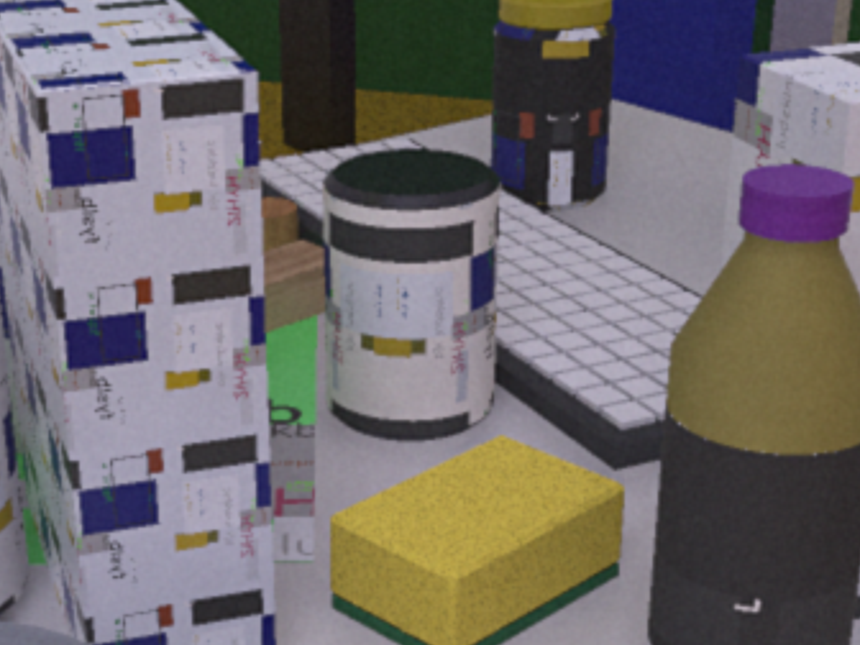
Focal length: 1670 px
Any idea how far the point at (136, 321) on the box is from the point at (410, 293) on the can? about 8.6 in
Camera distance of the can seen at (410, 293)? about 27 in
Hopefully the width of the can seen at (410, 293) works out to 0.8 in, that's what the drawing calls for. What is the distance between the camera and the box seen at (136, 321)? about 19.3 in
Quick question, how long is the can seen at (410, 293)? about 4.9 in
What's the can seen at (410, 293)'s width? about 2.8 in
